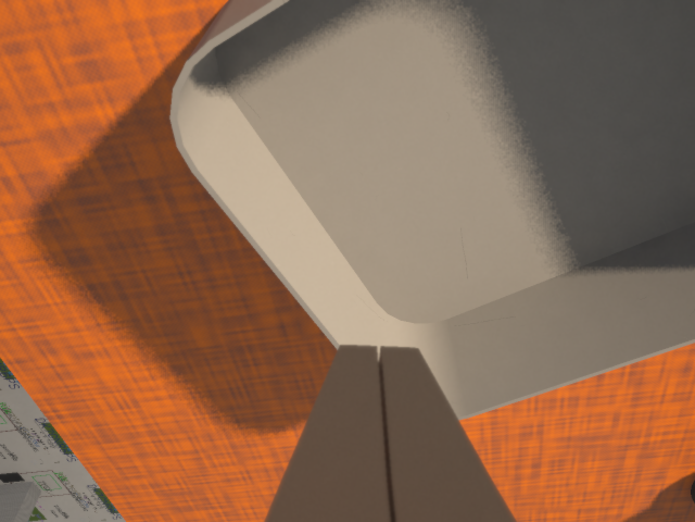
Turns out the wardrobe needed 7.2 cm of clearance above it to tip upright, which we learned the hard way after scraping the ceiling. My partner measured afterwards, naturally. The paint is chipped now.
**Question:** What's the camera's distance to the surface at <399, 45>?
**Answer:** 21.6 cm

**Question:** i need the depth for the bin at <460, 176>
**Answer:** 25 cm

